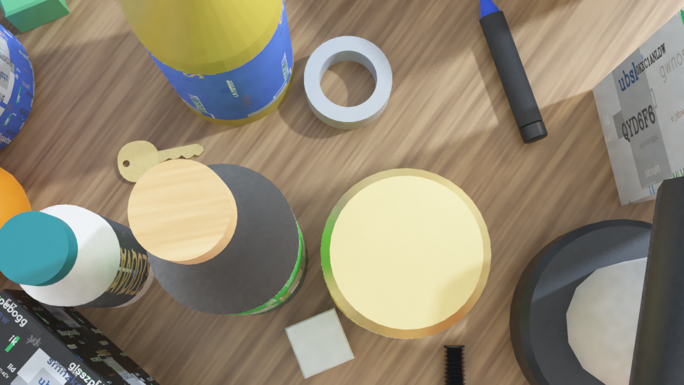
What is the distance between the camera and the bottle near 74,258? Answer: 361 mm
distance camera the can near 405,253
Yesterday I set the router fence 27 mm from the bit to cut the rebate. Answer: 374 mm
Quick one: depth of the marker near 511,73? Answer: 484 mm
